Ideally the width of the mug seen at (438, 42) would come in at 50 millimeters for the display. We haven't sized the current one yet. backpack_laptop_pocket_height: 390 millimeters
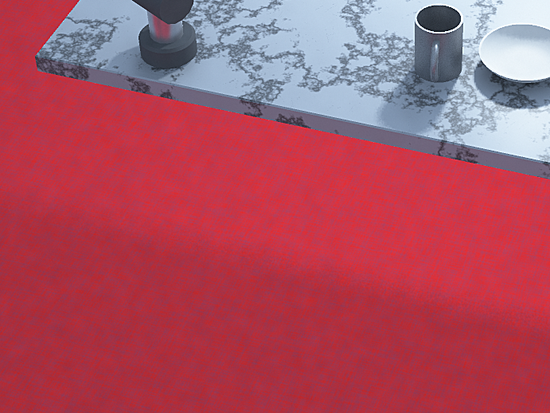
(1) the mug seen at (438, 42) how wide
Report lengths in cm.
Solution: approximately 6 centimetres
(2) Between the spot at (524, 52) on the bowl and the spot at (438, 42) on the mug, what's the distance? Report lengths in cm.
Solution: approximately 16 centimetres
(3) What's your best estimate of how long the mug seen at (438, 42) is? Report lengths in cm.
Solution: approximately 11 centimetres
